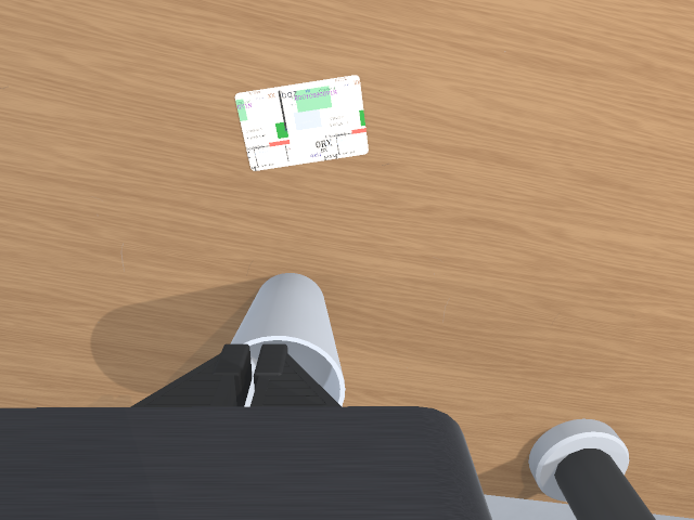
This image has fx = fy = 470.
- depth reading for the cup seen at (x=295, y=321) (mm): 293
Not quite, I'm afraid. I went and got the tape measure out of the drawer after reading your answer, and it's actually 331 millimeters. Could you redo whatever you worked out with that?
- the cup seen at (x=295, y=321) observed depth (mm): 331
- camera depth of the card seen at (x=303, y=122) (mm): 375
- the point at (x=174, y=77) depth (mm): 358
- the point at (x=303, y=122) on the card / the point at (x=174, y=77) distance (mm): 102
